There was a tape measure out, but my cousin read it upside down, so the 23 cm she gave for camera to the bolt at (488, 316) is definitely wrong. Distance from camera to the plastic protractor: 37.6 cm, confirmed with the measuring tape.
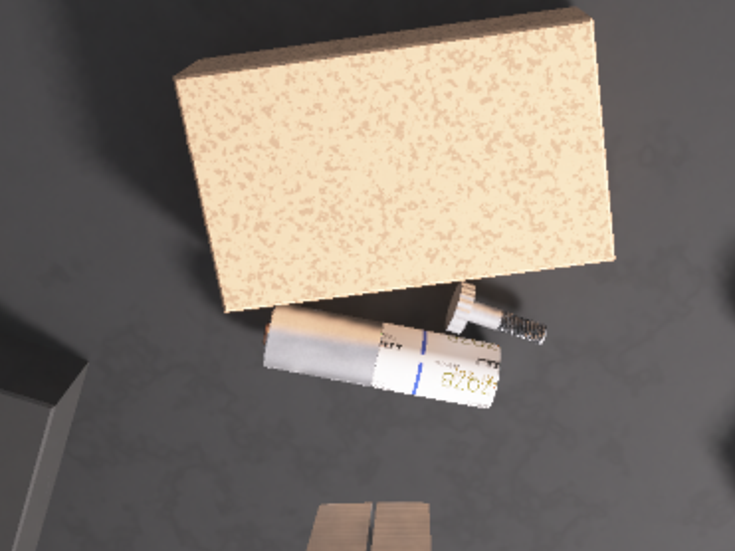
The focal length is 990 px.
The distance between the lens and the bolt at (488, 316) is 27.6 cm.
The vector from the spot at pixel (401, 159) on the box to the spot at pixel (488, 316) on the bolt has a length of 5.9 cm.
